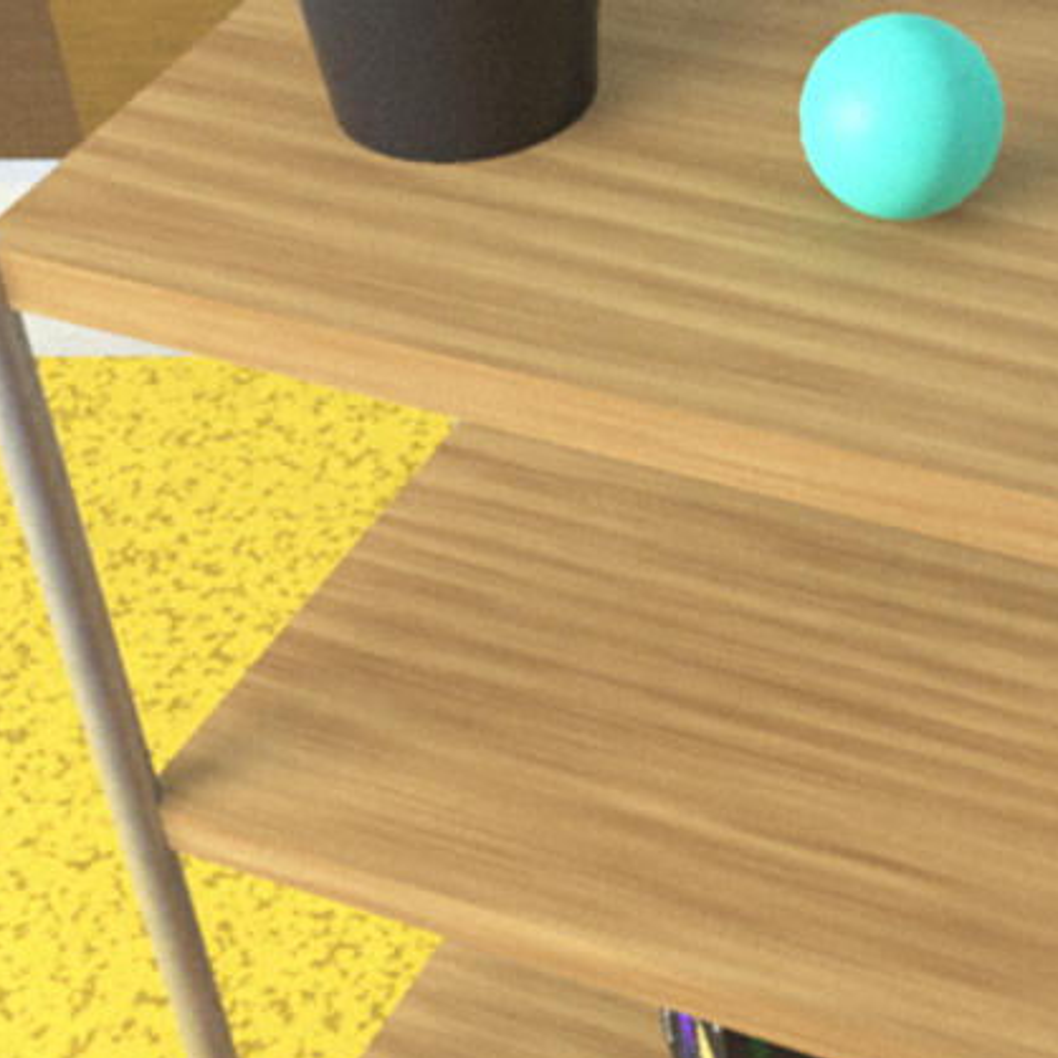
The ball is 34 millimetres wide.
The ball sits 454 millimetres from the camera.
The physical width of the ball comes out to 34 millimetres.
